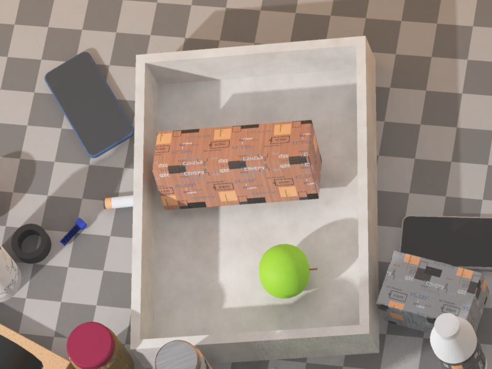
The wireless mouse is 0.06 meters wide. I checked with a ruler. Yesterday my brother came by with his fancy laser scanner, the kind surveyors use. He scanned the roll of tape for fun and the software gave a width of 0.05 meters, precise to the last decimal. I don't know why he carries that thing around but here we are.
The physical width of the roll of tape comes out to 0.05 meters.
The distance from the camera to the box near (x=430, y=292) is 3.78 meters.
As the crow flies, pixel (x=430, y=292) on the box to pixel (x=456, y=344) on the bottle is 0.12 meters.
